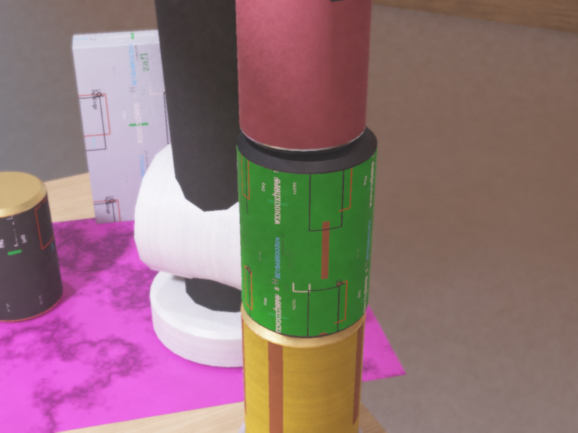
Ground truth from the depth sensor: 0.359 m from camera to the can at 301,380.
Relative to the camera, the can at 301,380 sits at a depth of 0.359 m.
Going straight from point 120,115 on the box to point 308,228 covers 0.315 m.
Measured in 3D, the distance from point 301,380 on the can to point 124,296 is 0.229 m.
